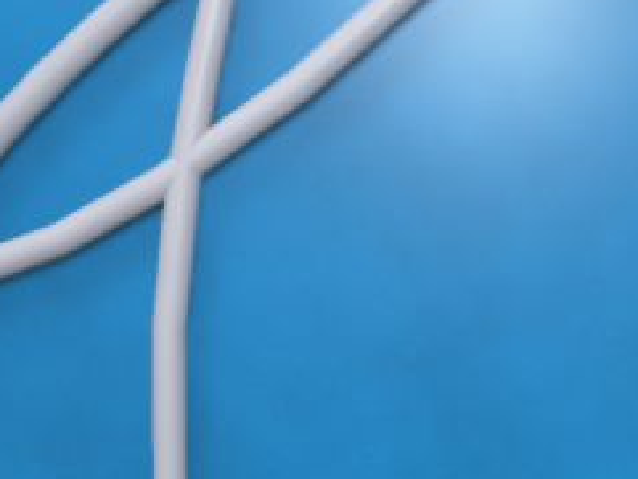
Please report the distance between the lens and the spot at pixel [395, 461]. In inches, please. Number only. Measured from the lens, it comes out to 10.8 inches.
10.8

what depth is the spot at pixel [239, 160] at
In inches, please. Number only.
10.9

